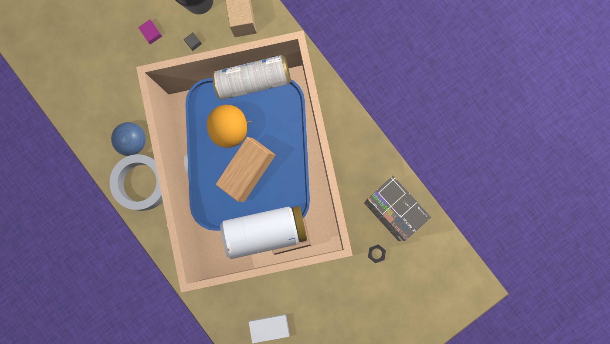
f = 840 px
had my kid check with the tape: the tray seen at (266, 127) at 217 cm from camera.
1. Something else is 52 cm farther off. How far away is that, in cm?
269 cm
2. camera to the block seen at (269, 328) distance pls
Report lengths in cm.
224 cm
